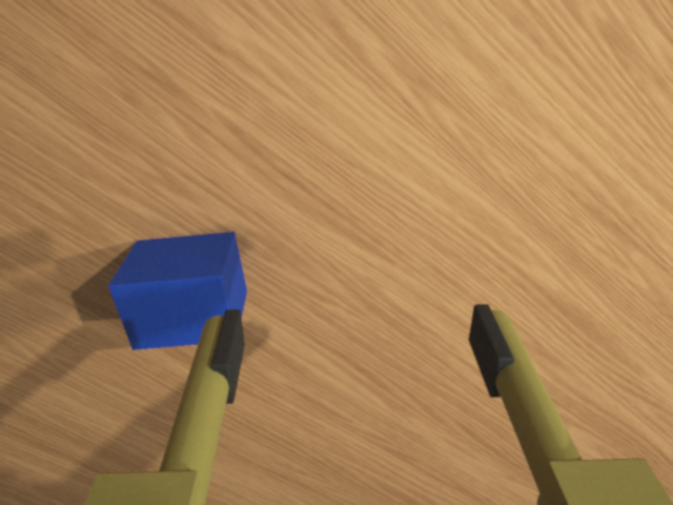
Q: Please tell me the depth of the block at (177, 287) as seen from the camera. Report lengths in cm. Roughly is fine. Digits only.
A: 24
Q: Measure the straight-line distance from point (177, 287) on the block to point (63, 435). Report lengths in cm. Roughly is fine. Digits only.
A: 19
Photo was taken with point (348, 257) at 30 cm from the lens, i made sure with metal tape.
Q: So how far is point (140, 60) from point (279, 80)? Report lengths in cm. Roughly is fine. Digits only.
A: 7
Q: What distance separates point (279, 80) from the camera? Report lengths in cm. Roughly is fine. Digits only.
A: 25
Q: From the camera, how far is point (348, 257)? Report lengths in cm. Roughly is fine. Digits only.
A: 30
